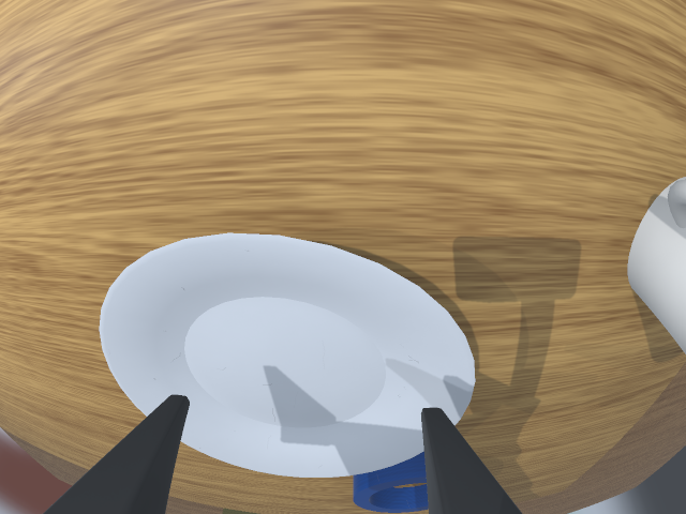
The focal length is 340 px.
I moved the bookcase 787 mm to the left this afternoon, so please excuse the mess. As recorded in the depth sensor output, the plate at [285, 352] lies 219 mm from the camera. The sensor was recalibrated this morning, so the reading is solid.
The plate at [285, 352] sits 219 mm from the camera.
